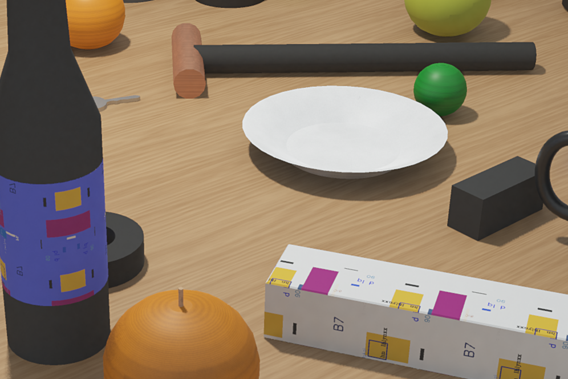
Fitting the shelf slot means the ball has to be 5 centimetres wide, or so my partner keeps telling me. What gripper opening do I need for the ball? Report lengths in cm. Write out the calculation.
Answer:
Depth ≈ 96.0 cm
Endpoints: (419, 73), (463, 101)
Span in the image = sqrt((463 - 419)^2 + (101 - 73)^2) = 52 px
Focal length ≈ 1200 px
Real span = depth * span in the image / focal length = 96.0 * 52 / 1200 = 4.2 cm
